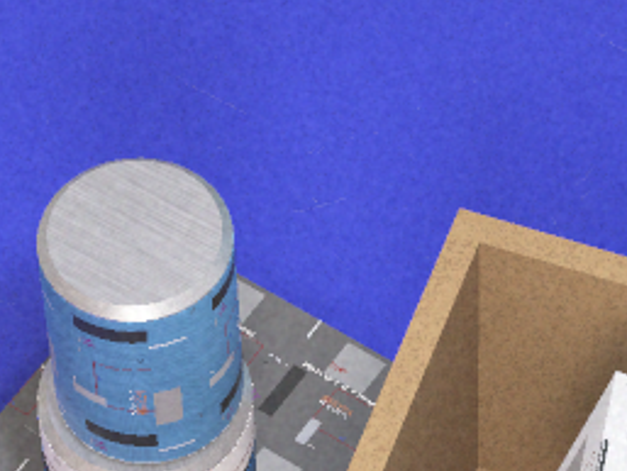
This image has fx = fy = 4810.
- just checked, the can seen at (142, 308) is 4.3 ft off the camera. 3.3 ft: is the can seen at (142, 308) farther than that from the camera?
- yes
